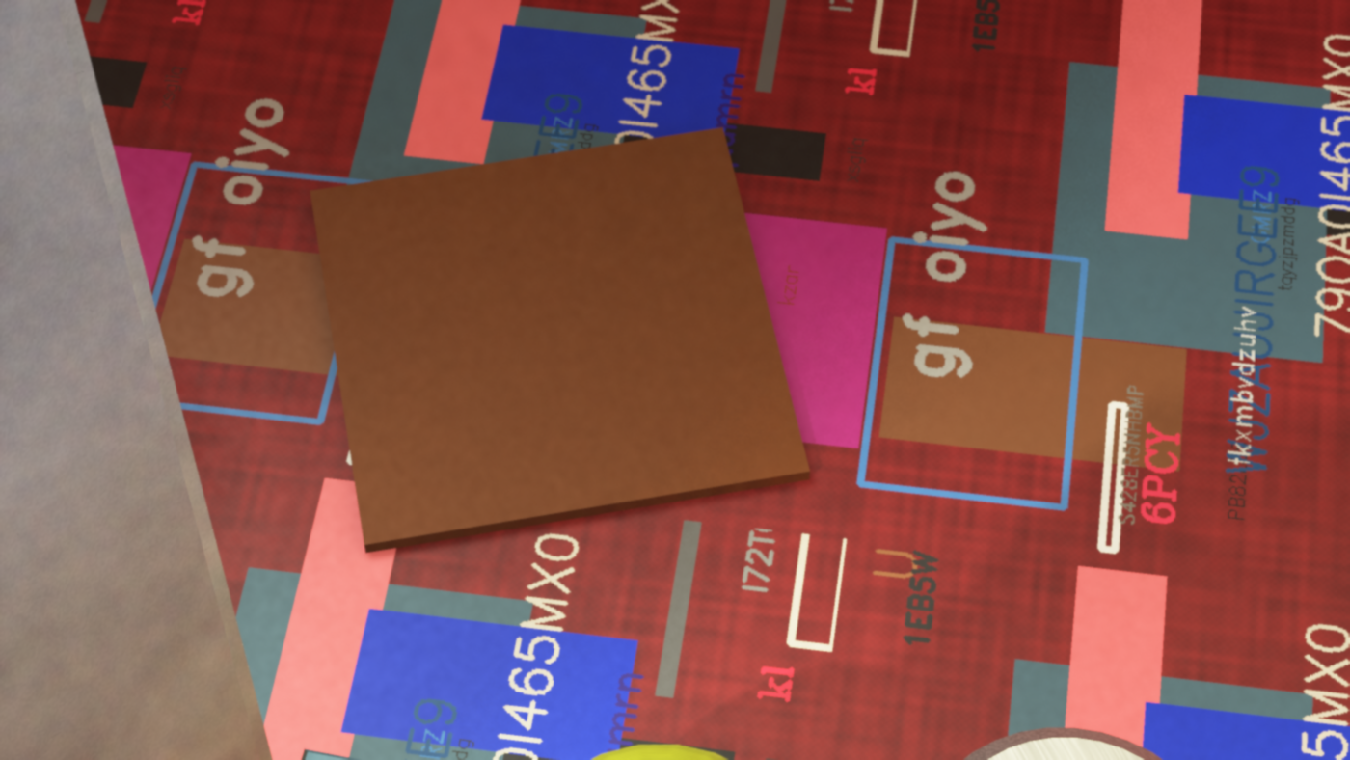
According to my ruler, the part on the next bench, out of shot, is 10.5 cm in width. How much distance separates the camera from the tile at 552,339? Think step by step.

Real size: about 10.3 cm
Edges: (337, 372), (765, 301)
Size in the image = sqrt((765 - 337)^2 + (372 - 301)^2) = 434 px
Focal length: about 3050 px
Distance = focal length * real size / size in the image = 3050 * 10.3 / 434 = 72.4 cm
